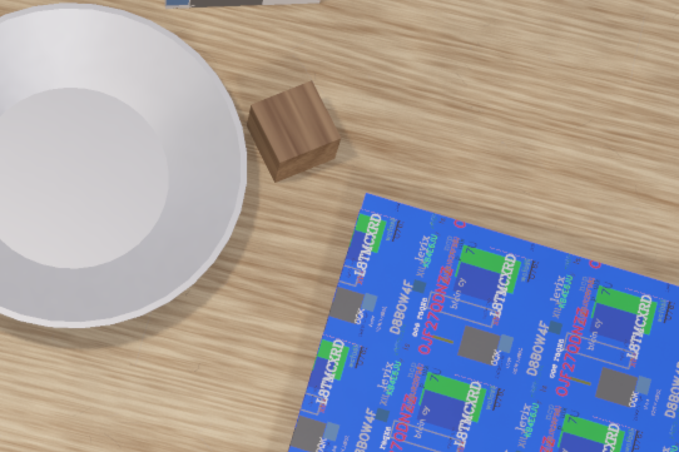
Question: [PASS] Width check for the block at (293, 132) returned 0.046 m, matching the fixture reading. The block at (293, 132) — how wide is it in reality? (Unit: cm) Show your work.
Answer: True span ≈ 4.6 cm (as stated)
So the width is 4.6 cm.
